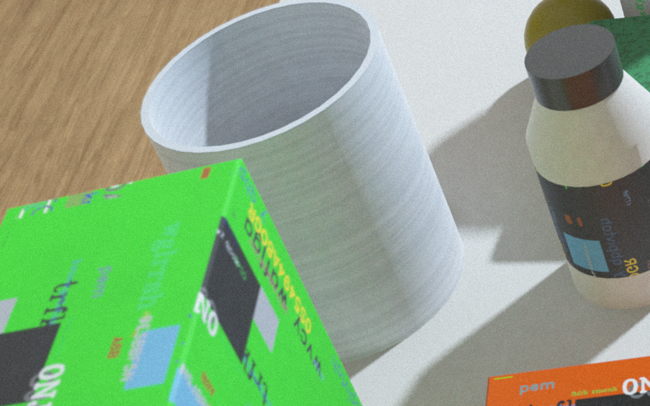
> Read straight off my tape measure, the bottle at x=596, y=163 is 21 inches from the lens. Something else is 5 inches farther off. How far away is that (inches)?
26 inches
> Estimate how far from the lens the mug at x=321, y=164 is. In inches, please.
approximately 21.8 inches
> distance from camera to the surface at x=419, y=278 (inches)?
approximately 23.7 inches
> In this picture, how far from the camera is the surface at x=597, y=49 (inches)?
approximately 20.8 inches
